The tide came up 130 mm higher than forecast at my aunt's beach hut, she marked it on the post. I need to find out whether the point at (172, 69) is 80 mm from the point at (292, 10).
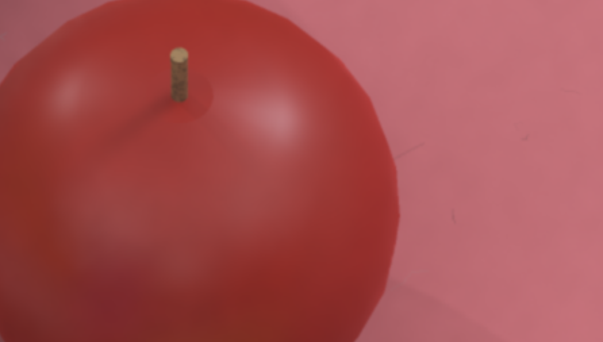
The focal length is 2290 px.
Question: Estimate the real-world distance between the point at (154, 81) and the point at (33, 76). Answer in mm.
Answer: Close to 21 mm.

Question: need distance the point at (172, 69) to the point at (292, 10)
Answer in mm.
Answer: Roughly 98 mm.

